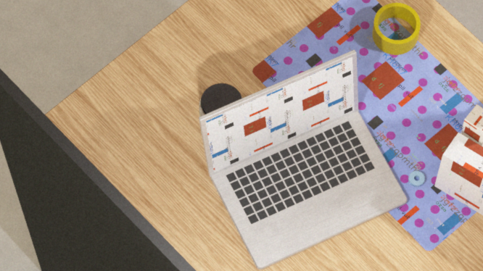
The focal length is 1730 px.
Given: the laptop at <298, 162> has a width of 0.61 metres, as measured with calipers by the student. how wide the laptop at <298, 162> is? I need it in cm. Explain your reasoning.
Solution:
Actual size ≈ 61.0 cm (your figure)
There's nothing to calculate: the width is 61.0 cm.
